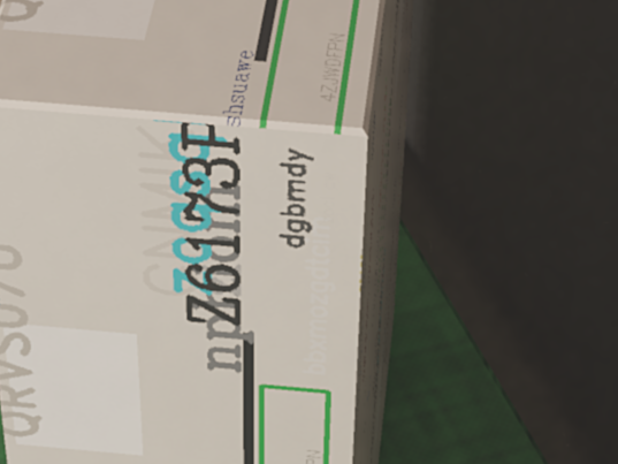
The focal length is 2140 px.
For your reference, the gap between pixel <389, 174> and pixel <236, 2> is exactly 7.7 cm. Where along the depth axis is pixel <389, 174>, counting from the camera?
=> 30 cm
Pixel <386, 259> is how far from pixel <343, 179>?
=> 10.3 cm
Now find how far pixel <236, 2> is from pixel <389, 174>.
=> 7.7 cm
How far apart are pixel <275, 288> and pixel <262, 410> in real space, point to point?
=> 1.9 cm
